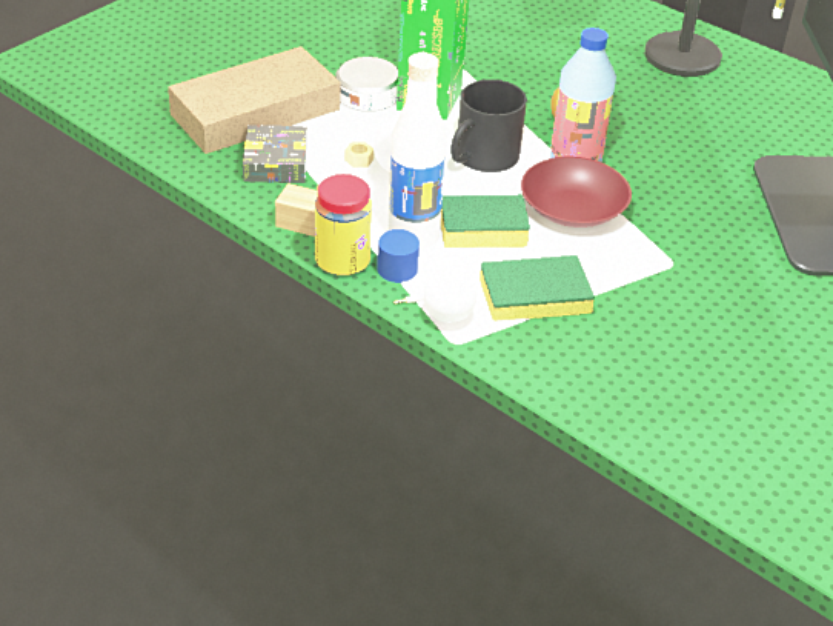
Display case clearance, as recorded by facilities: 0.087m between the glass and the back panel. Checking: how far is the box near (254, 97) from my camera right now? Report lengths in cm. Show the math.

Physical span ≈ 20.6 cm
Opposite edges: (178, 122), (333, 75)
Span in pixels = √((333 − 178)² + (122 − 75)²) = 162 px
Focal length ≈ 1330 px
Depth = focal length × physical span / span in pixels = 1330 × 20.6 / 162 = 169.1 cm
